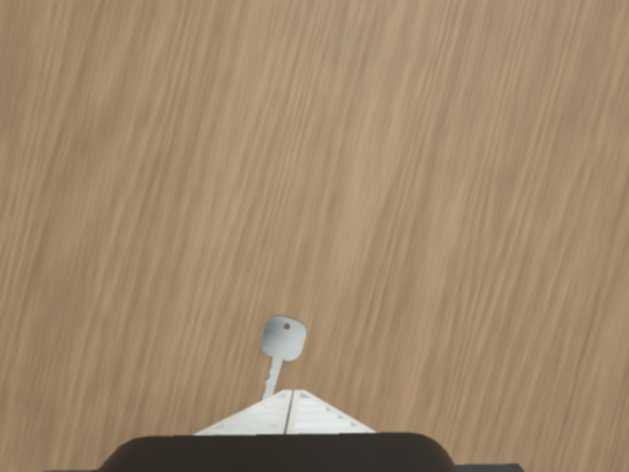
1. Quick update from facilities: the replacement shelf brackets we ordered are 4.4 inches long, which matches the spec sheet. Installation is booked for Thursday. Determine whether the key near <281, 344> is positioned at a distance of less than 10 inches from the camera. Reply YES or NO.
YES
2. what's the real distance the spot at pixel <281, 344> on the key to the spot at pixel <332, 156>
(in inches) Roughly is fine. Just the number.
5
